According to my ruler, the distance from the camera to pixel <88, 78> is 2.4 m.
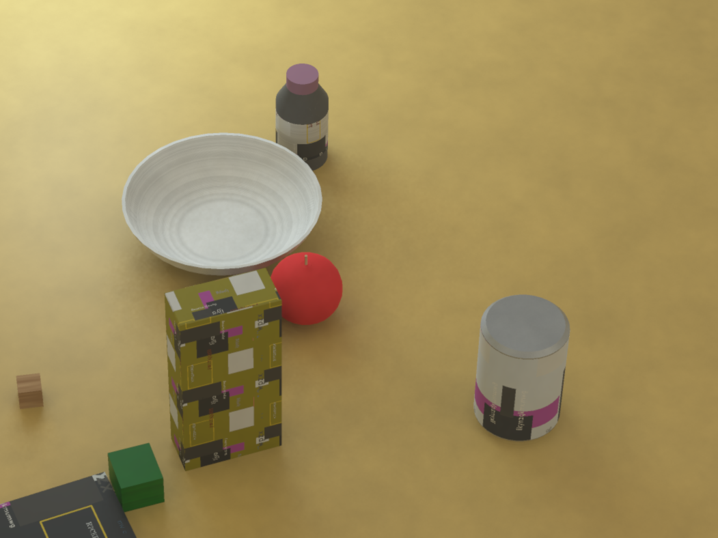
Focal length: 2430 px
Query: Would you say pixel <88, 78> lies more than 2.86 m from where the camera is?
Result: Nope
